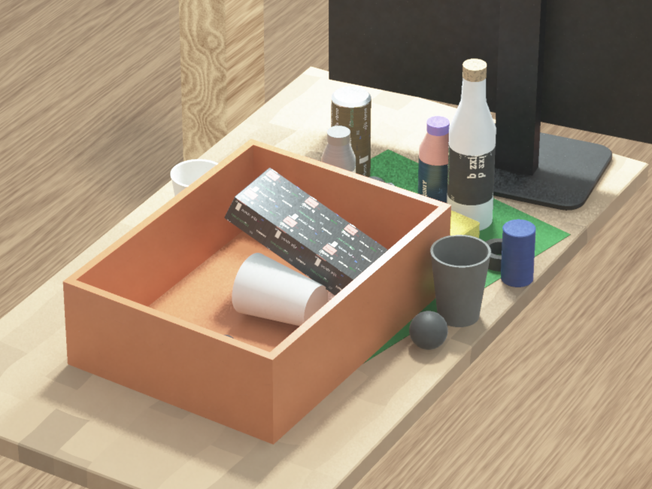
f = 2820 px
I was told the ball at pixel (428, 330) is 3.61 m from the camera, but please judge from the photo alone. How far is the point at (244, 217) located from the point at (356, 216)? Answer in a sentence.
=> The vector from the point at (244, 217) to the point at (356, 216) has a length of 0.18 m.
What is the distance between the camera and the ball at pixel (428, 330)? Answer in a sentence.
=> Along the camera's viewing axis, the ball at pixel (428, 330) is 3.42 m out.
